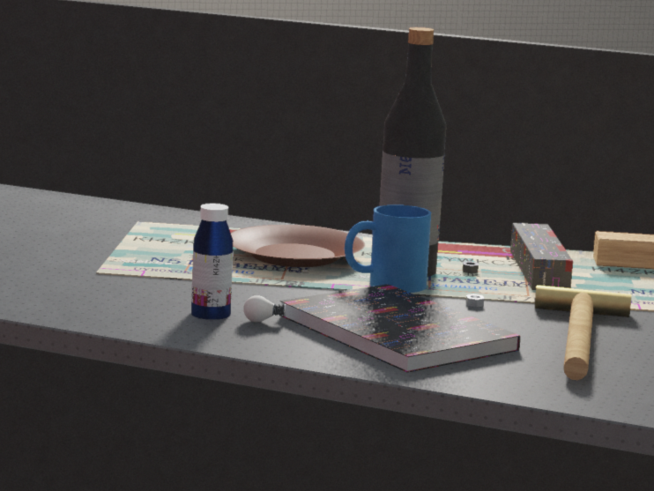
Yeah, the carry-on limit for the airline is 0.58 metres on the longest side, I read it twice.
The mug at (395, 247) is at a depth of 2 metres.
